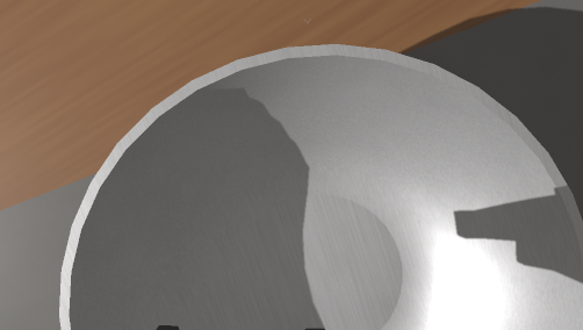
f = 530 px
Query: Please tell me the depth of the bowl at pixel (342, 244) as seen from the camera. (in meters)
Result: 0.204
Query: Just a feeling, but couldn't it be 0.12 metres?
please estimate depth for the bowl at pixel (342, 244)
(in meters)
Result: 0.204
